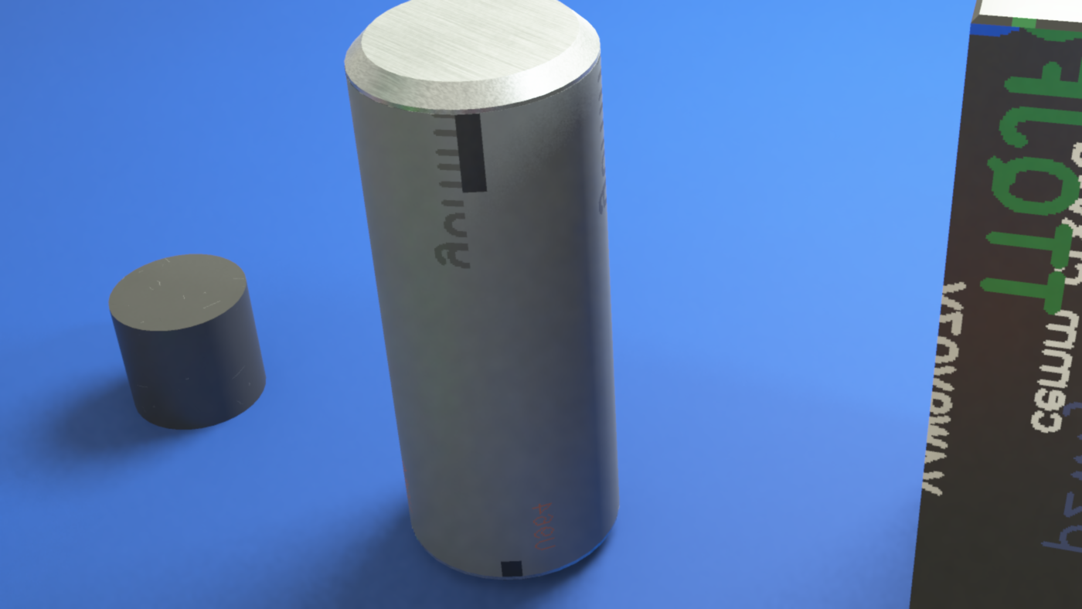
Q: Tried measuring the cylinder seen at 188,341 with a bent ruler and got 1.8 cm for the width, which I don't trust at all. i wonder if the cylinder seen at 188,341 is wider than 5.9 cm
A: No.
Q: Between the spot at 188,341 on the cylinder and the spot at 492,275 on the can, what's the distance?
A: 12.8 cm.
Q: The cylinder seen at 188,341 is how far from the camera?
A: 41.6 cm.
